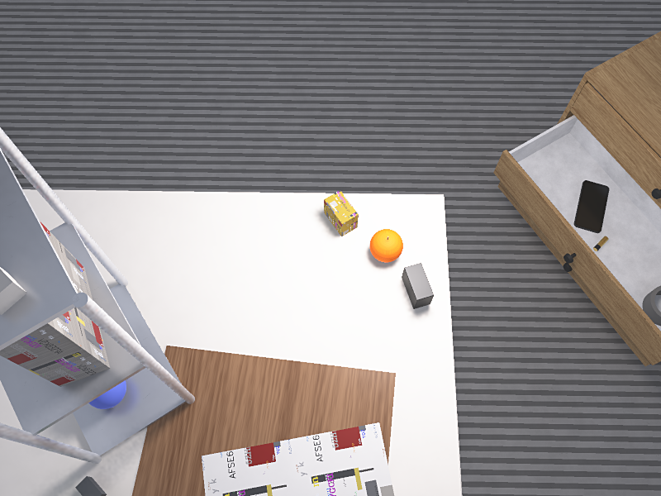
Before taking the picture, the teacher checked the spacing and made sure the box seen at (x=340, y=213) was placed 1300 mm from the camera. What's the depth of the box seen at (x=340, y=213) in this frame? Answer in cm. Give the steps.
Depth = 130.0 cm, as given
So the depth is 130.0 cm.
